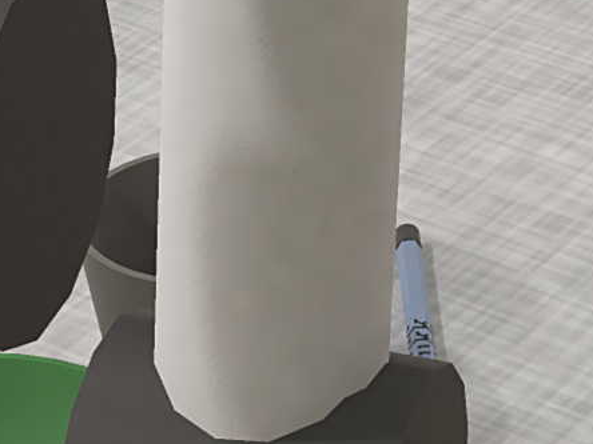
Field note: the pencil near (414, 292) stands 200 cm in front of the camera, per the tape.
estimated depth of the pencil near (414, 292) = 200 cm.
